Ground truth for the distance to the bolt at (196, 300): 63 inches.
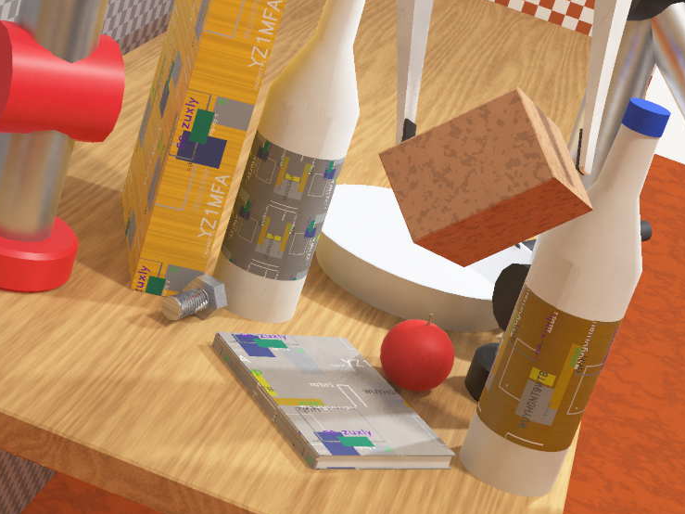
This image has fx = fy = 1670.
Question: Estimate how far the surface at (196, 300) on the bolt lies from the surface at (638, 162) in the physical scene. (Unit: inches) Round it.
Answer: ~18 inches

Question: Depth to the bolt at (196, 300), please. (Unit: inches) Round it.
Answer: 63 inches

